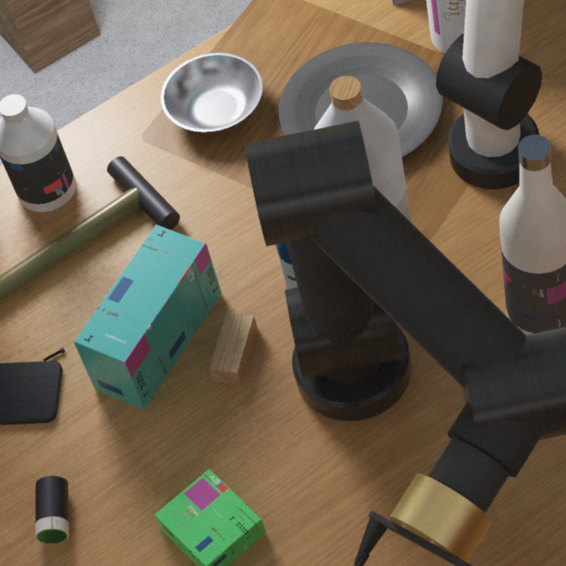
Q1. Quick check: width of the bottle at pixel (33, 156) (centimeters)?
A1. 7

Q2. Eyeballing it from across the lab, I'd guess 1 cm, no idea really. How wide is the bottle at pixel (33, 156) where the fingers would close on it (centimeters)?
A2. 7

